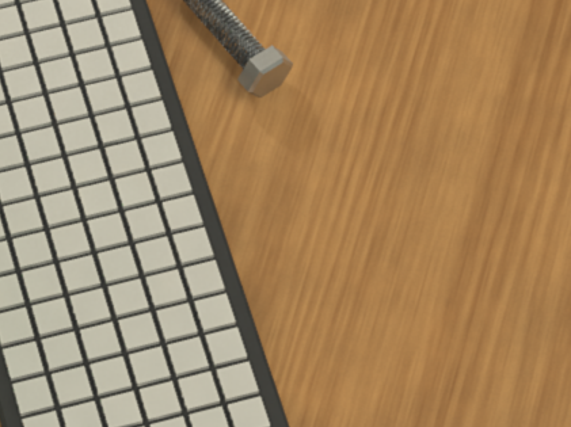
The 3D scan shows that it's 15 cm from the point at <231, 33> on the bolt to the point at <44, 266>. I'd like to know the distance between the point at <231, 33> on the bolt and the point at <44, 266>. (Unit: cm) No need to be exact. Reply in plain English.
15 cm
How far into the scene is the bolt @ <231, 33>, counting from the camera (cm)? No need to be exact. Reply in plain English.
The depth is 124 cm.
